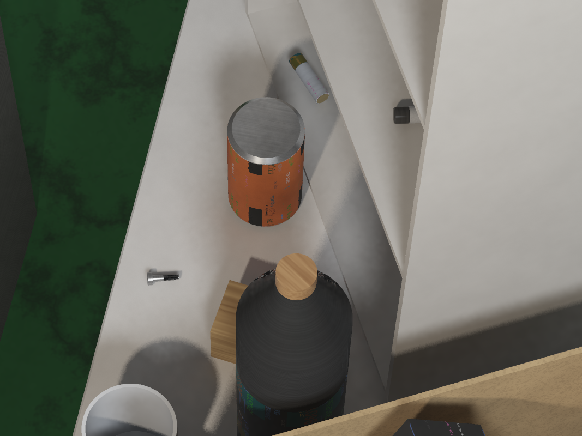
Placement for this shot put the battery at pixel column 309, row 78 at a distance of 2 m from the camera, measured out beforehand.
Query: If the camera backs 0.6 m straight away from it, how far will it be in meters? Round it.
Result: 2.6 m.
